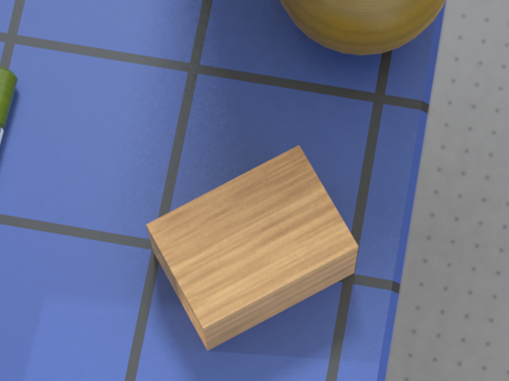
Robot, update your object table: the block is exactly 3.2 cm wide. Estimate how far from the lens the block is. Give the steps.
Actual size ≈ 3.2 cm (from the question)
Endpoints: (174, 289), (333, 204)
Size in pixels = sqrt((333 - 174)^2 + (289 - 204)^2) = 180 px
Focal length ≈ 1670 px
Depth = focal length * actual size / size in pixels = 1670 * 3.2 / 180 = 29.7 cm
